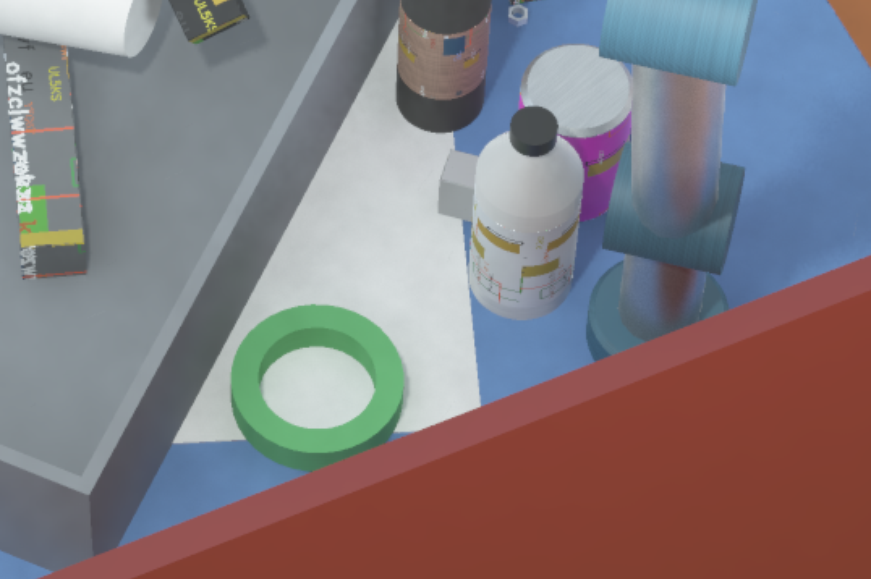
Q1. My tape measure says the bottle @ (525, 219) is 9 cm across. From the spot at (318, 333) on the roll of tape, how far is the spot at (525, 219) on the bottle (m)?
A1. 0.23 m

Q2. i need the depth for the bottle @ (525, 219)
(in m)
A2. 3.76 m

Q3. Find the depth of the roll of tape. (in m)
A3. 3.86 m

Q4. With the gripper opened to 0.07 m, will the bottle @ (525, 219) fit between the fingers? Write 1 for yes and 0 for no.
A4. 0

